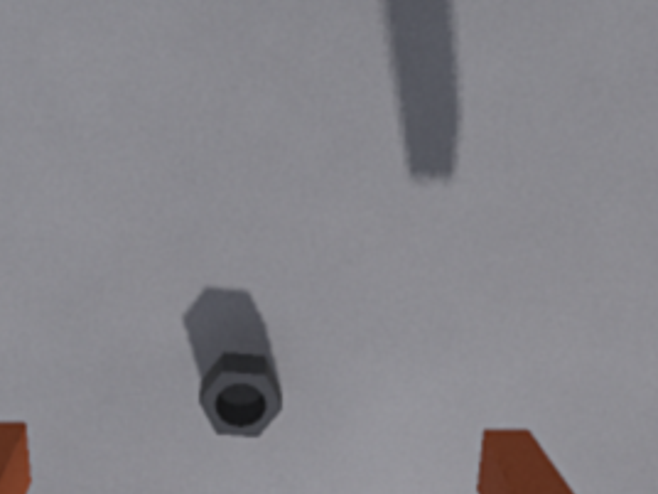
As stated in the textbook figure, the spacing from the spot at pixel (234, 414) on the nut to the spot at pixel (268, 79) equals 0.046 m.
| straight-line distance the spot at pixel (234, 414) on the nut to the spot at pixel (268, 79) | 0.046 m |
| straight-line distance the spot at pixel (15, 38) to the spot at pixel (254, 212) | 0.036 m |
